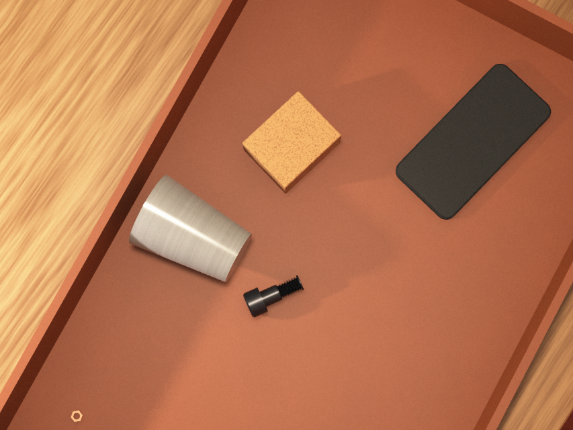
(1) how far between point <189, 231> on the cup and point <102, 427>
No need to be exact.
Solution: 0.21m
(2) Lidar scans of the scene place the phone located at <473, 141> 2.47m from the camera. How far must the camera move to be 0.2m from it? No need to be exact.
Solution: 2.27m
